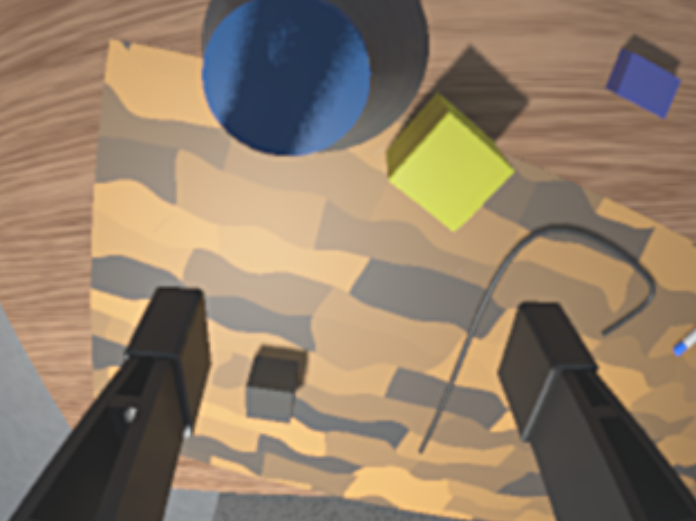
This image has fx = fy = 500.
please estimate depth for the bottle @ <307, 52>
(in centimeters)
8.1 centimetres
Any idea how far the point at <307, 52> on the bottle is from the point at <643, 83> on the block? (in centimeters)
21.9 centimetres
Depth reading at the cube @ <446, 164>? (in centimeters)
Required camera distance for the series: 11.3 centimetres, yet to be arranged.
22.1 centimetres
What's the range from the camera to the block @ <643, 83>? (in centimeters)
21.9 centimetres
